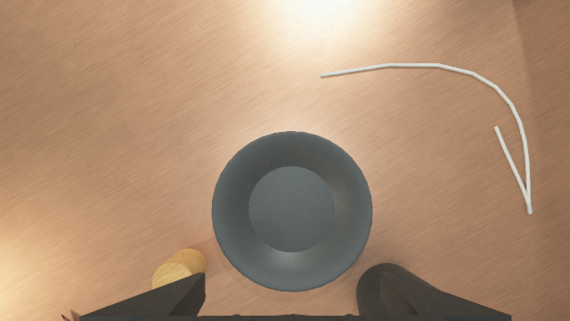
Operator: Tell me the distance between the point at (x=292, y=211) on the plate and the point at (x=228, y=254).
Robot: 7.3 centimetres
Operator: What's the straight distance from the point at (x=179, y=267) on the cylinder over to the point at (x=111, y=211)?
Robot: 10.4 centimetres
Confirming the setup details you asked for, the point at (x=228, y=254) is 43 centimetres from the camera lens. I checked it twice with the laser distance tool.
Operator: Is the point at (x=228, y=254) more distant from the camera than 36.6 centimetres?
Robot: Yes
